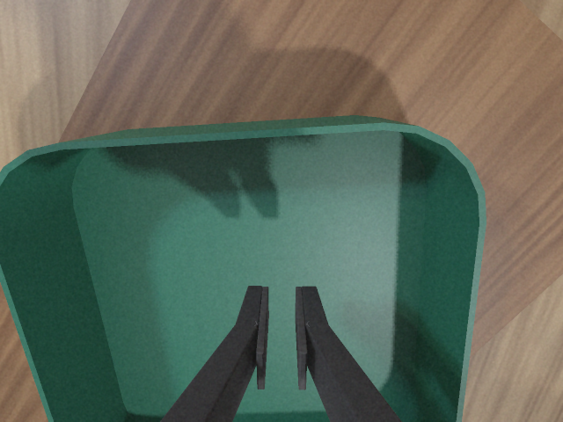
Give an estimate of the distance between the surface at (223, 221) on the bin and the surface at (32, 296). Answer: The distance is about 8.6 cm.
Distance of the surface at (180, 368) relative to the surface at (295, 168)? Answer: Straight line: 13.6 cm.
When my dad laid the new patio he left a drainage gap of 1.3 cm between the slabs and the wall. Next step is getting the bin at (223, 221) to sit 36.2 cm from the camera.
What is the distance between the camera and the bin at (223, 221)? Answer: Around 17.7 cm.
